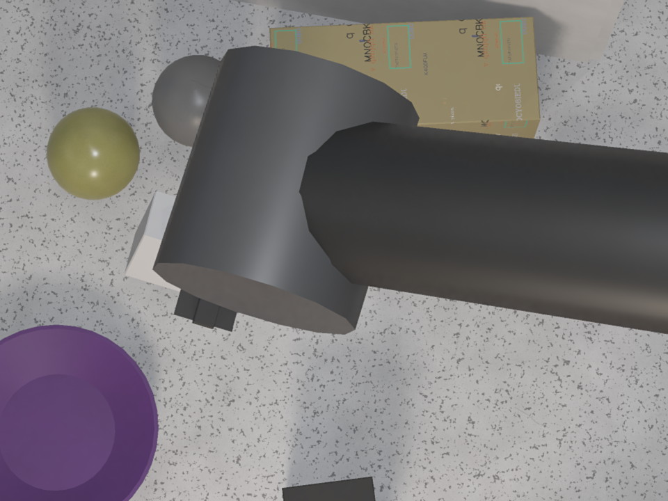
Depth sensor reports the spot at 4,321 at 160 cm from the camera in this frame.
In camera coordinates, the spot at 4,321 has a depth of 160 cm.
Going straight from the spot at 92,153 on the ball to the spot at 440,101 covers 28 cm.
